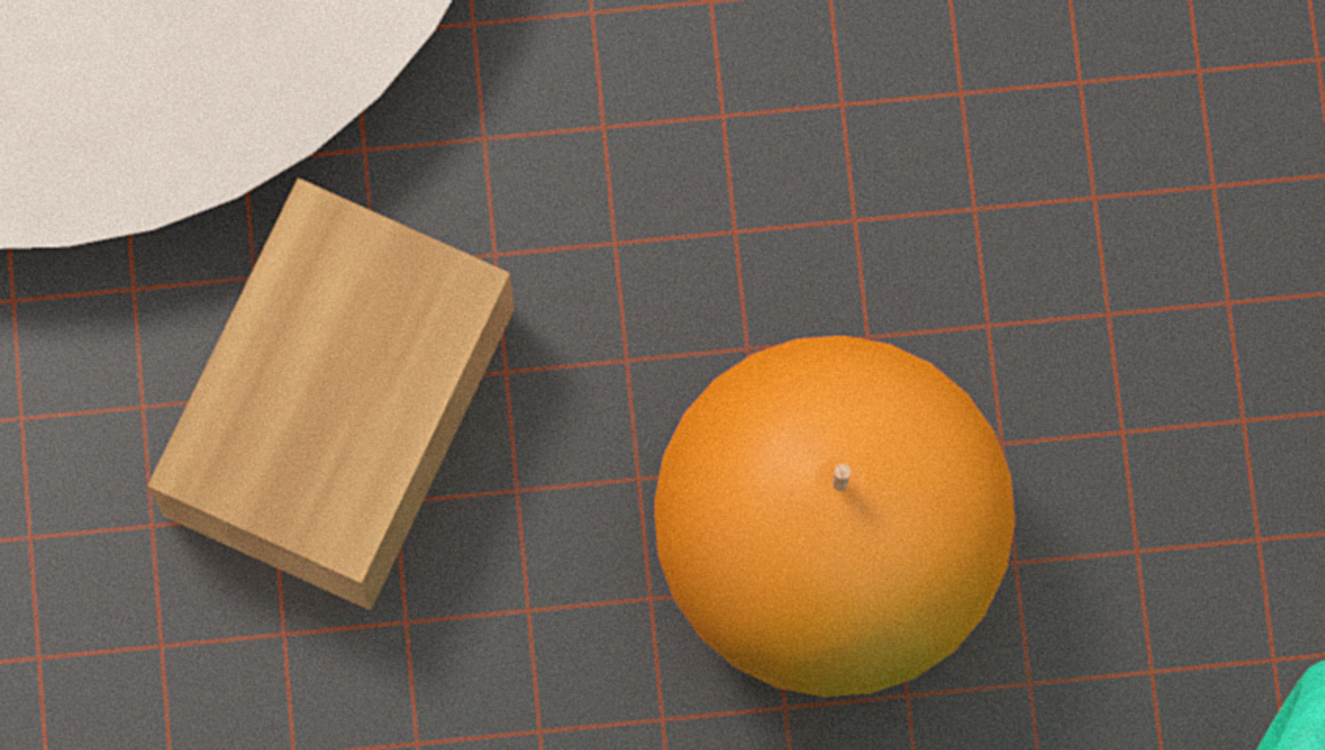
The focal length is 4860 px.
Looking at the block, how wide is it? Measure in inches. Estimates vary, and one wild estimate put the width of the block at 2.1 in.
roughly 1.7 in
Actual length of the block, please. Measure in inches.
Looks like 2.4 in.
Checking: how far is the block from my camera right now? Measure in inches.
Roughly 32.1 in from the viewpoint.
